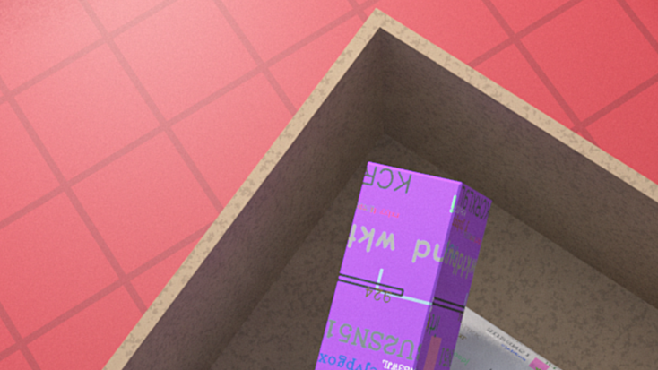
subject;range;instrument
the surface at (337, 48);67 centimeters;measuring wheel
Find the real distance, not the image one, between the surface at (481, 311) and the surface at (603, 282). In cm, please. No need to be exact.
5 centimeters
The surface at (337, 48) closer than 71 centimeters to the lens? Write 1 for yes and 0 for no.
1
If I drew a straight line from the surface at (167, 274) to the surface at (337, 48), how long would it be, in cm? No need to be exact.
12 centimeters
